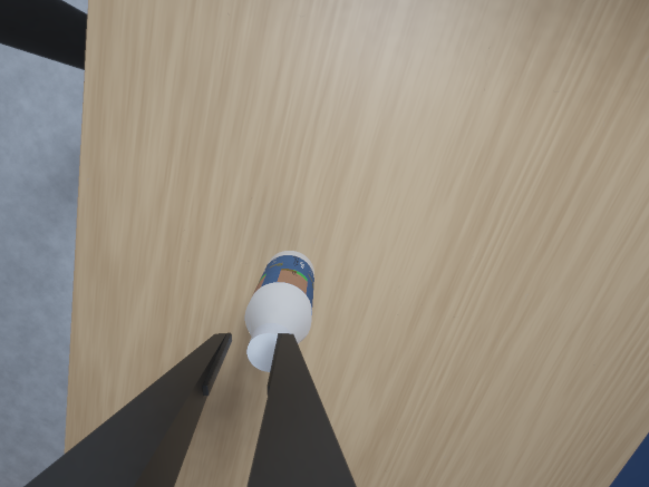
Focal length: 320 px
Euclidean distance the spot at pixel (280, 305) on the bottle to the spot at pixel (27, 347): 158.6 cm
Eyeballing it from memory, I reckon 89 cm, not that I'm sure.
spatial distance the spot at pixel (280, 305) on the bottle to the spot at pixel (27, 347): 158.6 cm
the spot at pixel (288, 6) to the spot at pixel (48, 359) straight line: 162 cm
